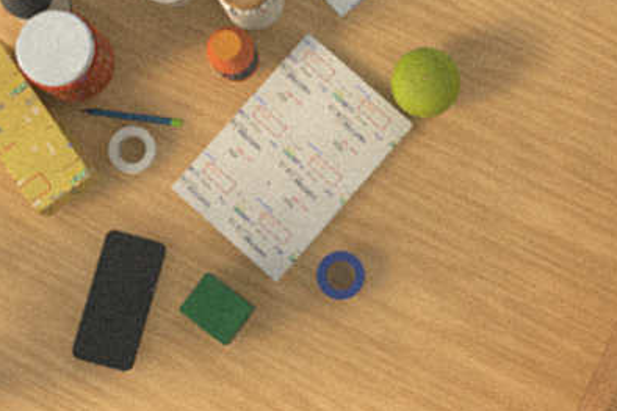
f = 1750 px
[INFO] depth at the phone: 1.9 m
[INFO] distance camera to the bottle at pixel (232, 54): 1.85 m
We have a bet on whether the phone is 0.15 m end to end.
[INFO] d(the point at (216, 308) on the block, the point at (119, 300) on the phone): 0.12 m
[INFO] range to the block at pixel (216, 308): 1.85 m
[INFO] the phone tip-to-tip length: 0.14 m
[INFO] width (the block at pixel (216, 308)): 0.06 m
